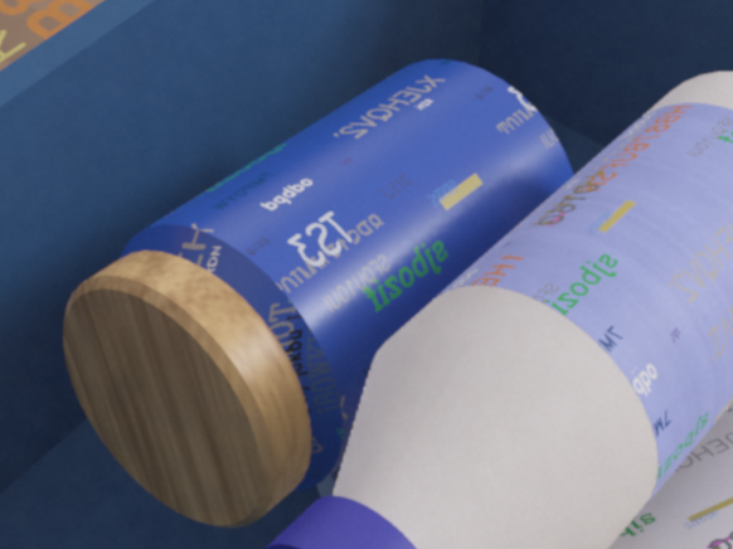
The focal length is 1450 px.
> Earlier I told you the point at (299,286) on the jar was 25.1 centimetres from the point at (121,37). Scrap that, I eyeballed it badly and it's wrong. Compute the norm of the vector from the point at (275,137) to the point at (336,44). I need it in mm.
approx. 31 millimeters
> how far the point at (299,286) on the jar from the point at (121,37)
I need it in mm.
approx. 80 millimeters
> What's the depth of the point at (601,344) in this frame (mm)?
approx. 252 millimeters
